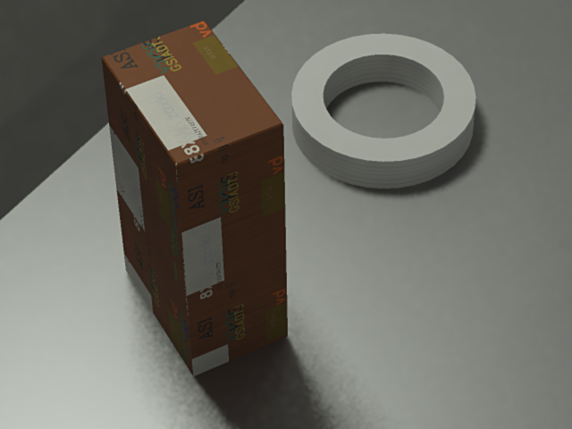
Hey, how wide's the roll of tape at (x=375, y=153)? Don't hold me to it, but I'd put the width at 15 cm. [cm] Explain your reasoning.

Depth ≈ 118.5 cm
Opposite edges: (291, 111), (474, 111)
Size in the image = 474 - 291 = 183 px
Focal length ≈ 1900 px
Physical size = depth · size in the image / focal length = 118.5 · 183 / 1900 = 11.4 cm
